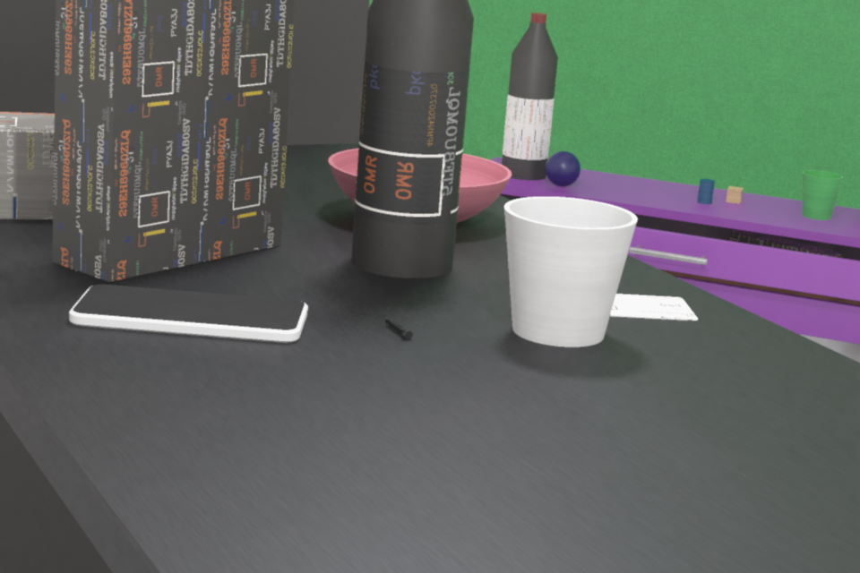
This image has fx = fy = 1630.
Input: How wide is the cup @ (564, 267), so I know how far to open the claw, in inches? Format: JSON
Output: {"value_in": 2.8}
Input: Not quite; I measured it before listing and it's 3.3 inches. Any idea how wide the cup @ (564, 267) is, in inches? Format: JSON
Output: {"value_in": 3.3}
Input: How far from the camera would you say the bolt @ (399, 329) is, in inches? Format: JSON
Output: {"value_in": 48.1}
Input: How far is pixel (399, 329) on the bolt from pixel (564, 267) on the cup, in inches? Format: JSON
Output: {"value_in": 5.2}
